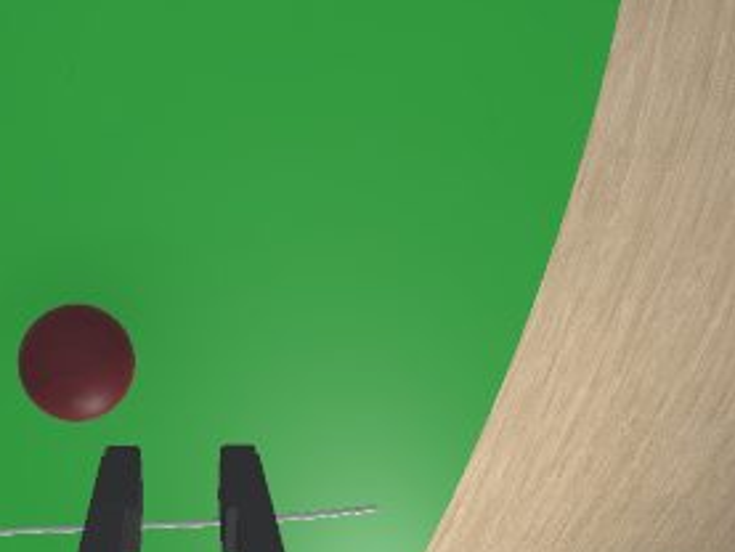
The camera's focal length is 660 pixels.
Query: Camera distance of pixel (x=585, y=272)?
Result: approx. 150.7 centimeters
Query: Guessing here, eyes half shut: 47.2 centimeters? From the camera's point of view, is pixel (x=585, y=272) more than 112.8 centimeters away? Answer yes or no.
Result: yes
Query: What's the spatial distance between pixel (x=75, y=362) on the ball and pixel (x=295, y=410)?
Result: approx. 10.8 centimeters
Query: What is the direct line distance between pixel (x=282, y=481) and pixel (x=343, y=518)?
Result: approx. 4.6 centimeters
